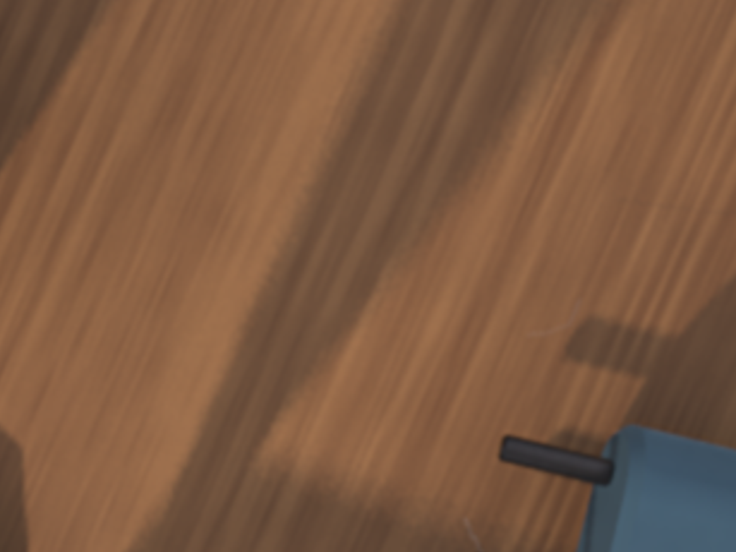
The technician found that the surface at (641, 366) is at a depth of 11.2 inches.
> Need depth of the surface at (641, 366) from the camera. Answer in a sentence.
The z-distance from the camera to the surface at (641, 366) is 11.2 inches.
